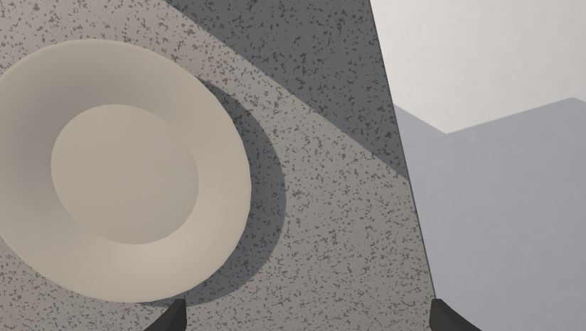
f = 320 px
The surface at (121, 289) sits 25.4 centimetres from the camera.
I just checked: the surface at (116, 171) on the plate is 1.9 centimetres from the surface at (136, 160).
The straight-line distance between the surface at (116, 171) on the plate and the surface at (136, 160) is 1.9 centimetres.
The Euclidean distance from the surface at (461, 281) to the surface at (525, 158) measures 54.8 centimetres.
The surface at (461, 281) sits 132.2 centimetres from the camera.
